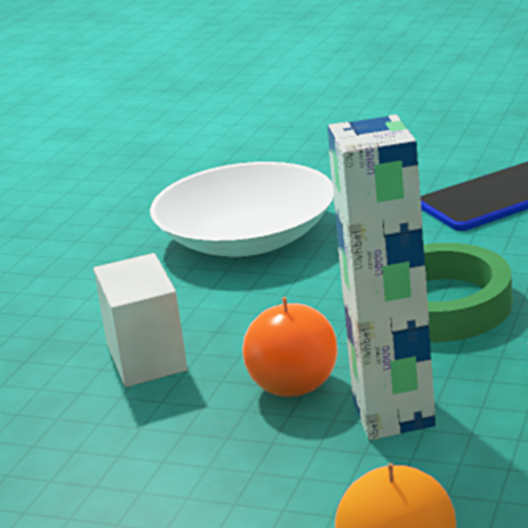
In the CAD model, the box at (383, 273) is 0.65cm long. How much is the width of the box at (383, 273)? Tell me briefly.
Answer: Something like 4.9cm.
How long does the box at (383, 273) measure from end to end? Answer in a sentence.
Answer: It looks closer to 19.5cm, so I'd double-check that 0.65cm.
